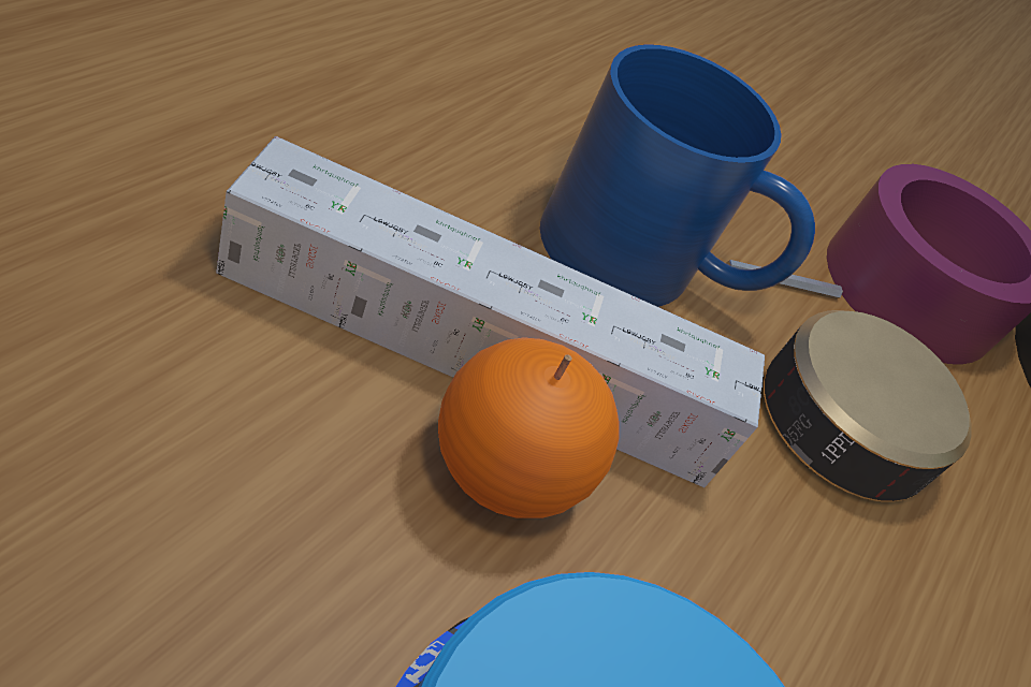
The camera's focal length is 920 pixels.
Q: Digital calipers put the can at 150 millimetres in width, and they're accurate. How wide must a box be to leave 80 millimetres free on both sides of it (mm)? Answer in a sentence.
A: Going by the figure you gave, it's 310 millimetres.
